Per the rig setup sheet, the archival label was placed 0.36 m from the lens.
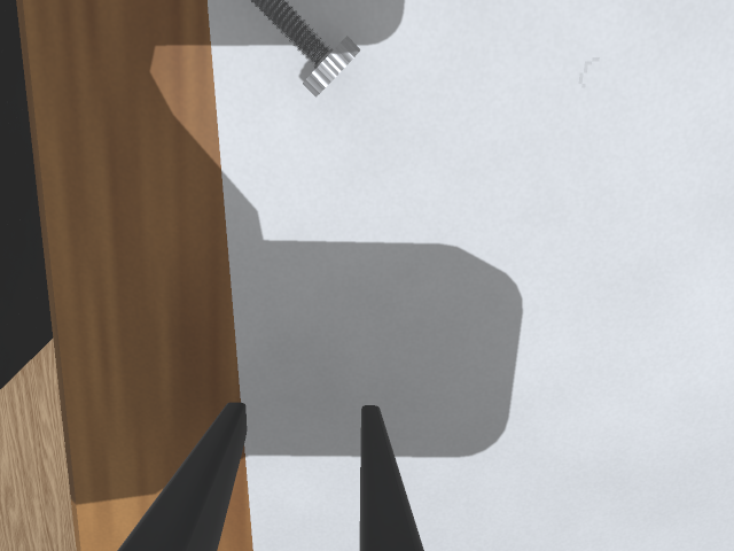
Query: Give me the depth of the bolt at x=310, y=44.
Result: ~0.088 m
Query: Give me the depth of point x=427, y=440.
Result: ~0.12 m
